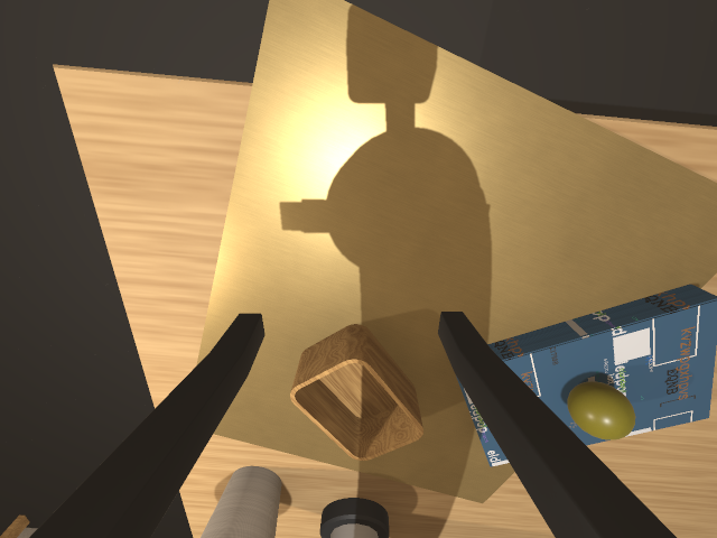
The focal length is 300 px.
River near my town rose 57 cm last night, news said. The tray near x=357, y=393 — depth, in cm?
29.5 cm
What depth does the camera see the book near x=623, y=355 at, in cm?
24.4 cm
